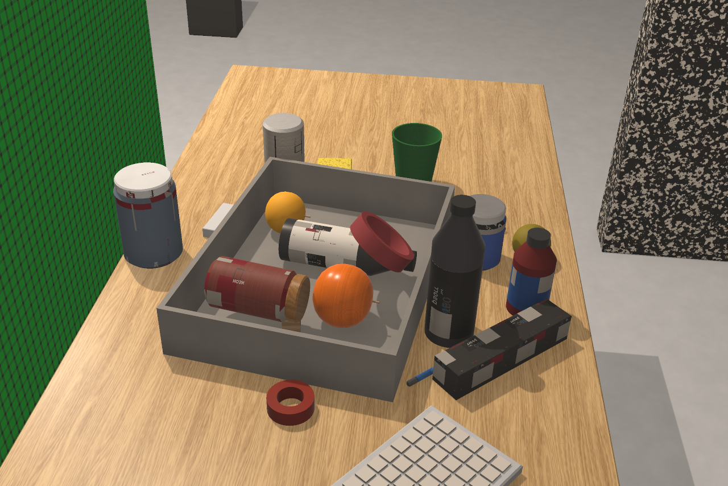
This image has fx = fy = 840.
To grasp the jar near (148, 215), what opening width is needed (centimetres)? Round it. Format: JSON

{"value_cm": 8}

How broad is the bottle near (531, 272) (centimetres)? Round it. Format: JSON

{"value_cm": 6}

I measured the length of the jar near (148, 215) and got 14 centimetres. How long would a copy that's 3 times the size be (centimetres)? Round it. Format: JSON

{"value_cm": 42}

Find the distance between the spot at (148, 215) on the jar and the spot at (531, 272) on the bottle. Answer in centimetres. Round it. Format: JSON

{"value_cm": 49}

